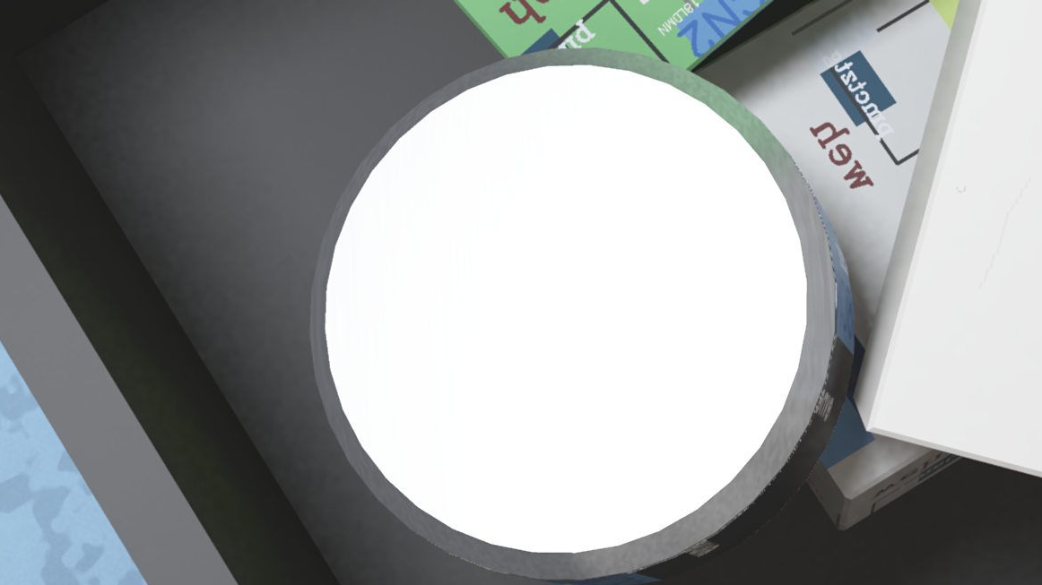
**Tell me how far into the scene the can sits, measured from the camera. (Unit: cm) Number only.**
37.8

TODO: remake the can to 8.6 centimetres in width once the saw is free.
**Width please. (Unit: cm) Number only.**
8.7

